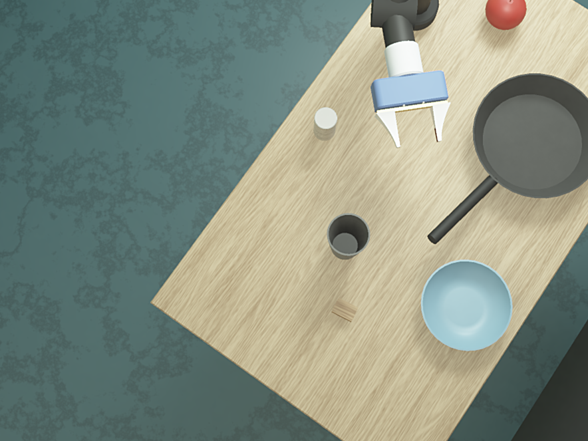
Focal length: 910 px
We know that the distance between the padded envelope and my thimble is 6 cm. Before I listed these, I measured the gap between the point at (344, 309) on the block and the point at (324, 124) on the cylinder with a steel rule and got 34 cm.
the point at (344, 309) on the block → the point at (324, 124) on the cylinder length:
34 cm
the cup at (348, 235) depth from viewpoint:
169 cm
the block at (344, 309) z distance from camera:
165 cm
